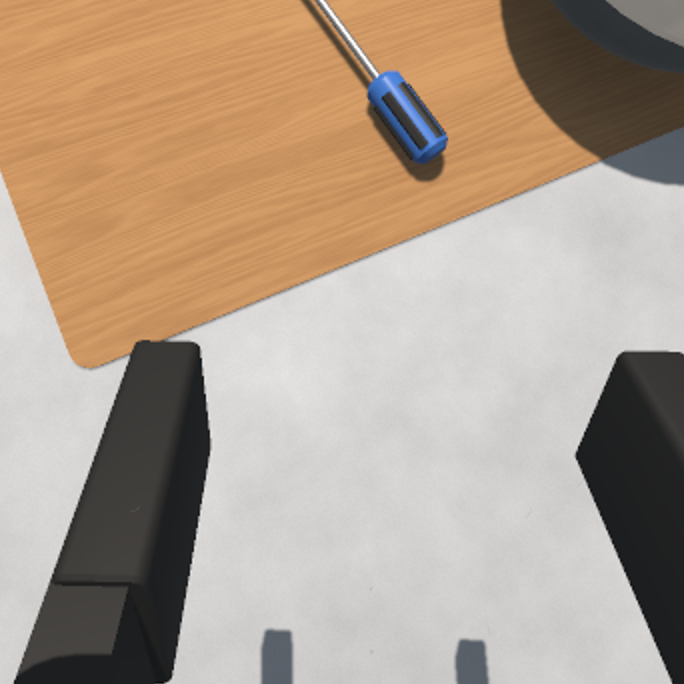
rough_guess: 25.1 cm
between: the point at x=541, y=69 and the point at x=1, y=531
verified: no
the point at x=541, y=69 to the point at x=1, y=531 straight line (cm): 33.9
